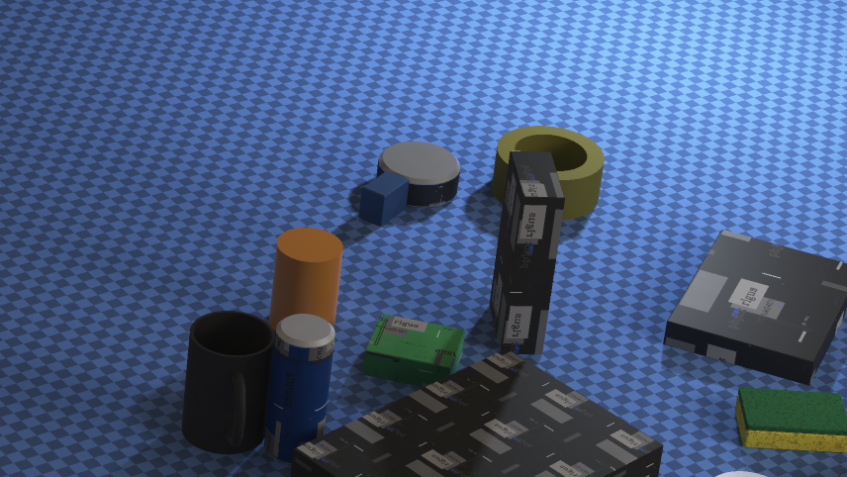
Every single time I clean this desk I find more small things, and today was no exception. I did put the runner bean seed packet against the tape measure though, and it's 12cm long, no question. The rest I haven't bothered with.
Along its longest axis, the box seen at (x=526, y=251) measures 19cm.
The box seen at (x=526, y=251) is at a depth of 334cm.
